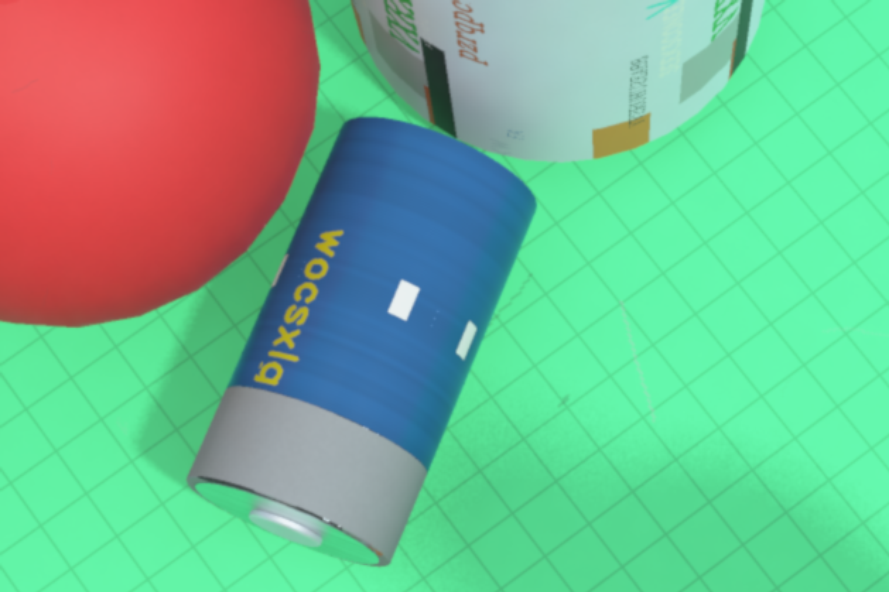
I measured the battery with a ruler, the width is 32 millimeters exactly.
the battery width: 32 millimeters
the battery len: 64 millimeters
